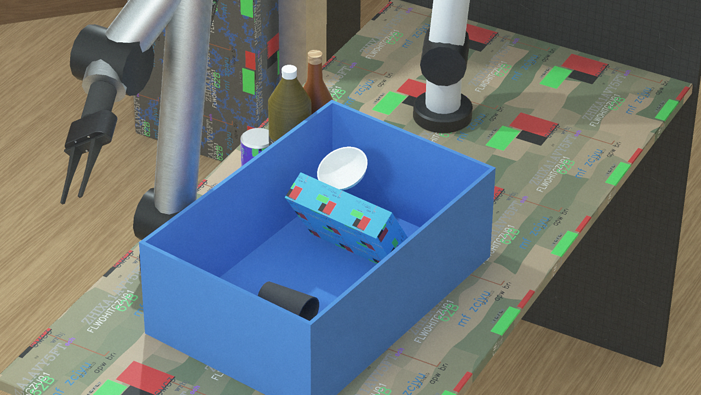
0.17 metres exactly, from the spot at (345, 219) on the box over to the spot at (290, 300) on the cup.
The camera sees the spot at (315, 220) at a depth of 3.48 metres.
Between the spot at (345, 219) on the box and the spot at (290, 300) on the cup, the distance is 0.17 metres.
